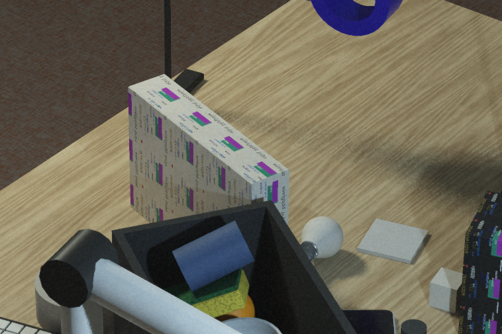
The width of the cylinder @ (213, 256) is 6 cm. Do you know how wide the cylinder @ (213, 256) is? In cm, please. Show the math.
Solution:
Real span ≈ 6.0 cm (from the question)
So the width is 6.0 cm.
